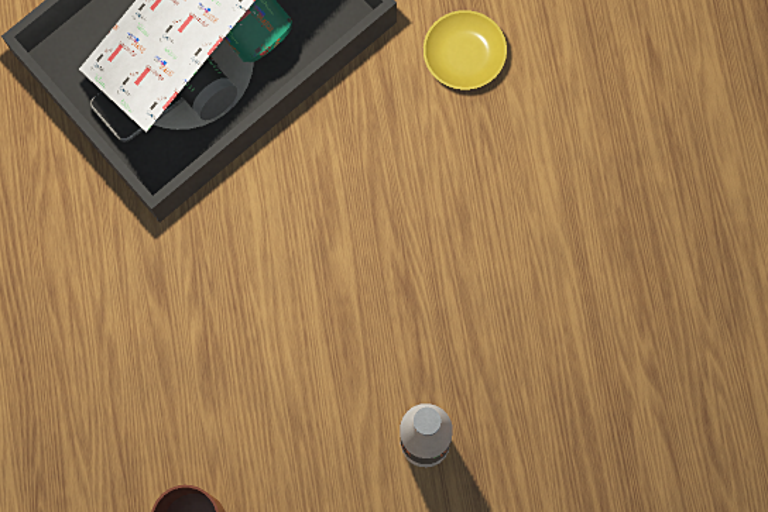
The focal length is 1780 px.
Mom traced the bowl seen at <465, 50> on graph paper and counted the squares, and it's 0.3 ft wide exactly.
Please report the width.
0.3 ft

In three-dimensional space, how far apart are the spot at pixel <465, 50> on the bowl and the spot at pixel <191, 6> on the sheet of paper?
1.1 ft

